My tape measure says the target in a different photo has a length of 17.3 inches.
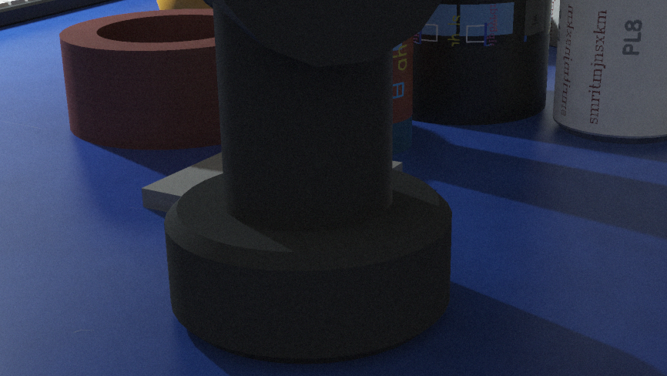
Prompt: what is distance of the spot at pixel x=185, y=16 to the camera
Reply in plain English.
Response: About 22.2 inches from the camera.

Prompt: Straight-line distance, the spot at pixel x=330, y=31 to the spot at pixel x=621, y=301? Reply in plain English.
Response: It comes to 5.3 inches.

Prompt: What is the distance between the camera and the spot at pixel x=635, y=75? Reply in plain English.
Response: 18.5 inches or so.

